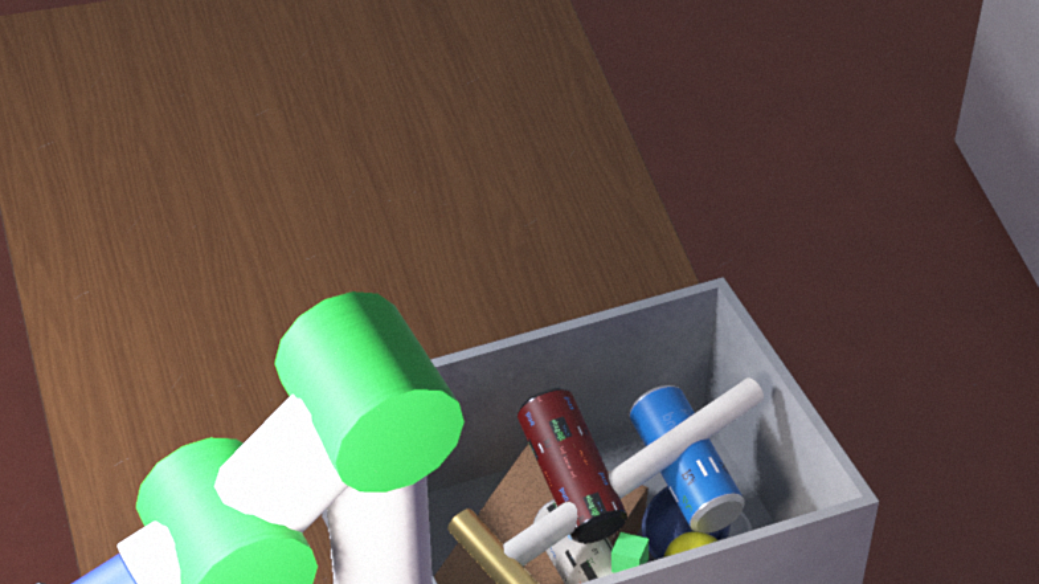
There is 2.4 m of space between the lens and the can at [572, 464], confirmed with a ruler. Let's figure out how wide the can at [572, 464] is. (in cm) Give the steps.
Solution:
Distance = 240.0 cm (your figure)
Opposite edges: (545, 477), (598, 453)
Size in pixels = √((598 - 545)² + (477 - 453)²) = 58 px
Focal length ≈ 2790 px
Real size = distance · size in pixels / focal length = 240.0 · 58 / 2790 = 5.0 cm
